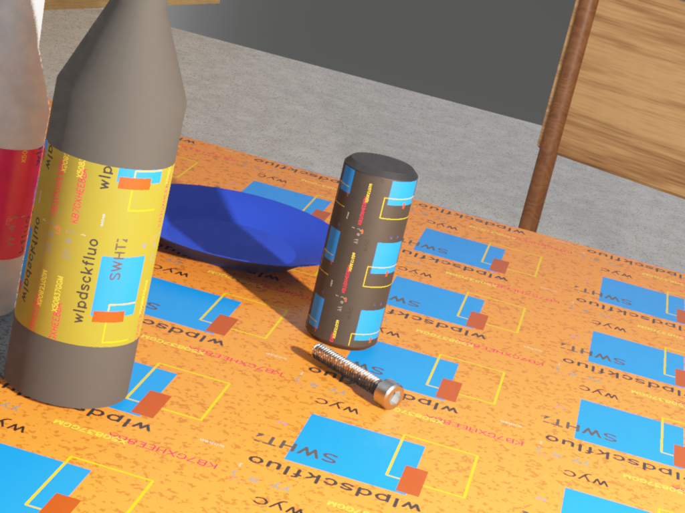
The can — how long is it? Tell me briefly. The longest visible dimension of the can is 140 millimetres.
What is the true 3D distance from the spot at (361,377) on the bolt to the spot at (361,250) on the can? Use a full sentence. A straight line from the spot at (361,377) on the bolt to the spot at (361,250) on the can would be 98 millimetres long.
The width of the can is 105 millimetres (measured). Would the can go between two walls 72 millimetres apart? Nope.
